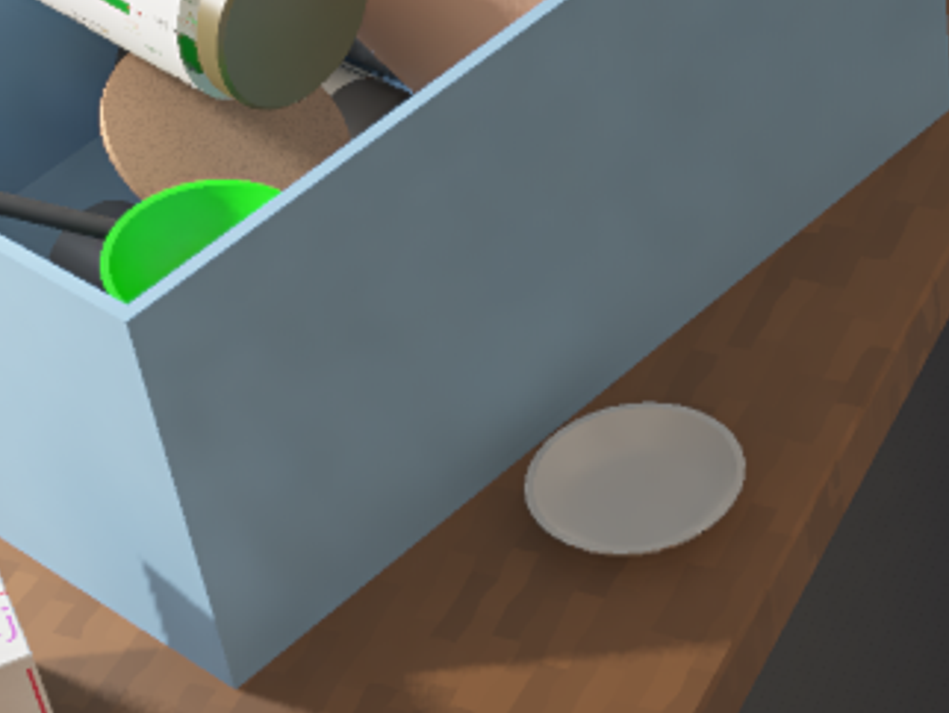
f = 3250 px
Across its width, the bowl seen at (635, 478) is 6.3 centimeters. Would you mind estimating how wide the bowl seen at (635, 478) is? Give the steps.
Actual size ≈ 6.3 cm (your figure)
There's nothing to calculate: the width is 6.3 cm.
